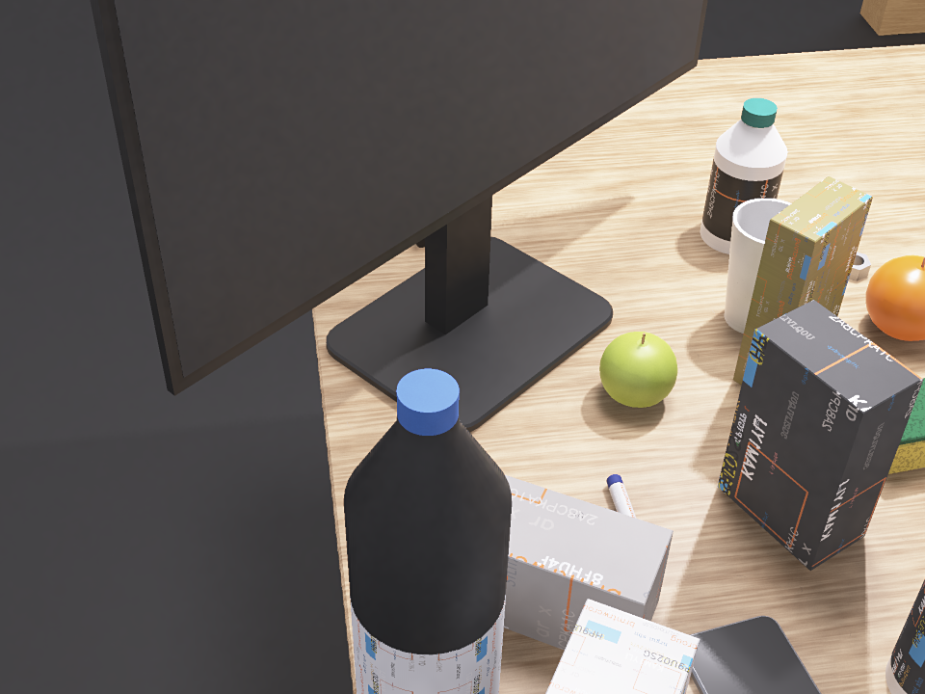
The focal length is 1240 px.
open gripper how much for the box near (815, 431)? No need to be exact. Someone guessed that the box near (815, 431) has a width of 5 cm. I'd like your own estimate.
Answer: 11 cm.
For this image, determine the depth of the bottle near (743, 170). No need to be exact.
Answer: 111 cm.
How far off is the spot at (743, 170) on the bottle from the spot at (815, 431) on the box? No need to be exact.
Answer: 35 cm.
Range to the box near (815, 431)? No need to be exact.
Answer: 84 cm.
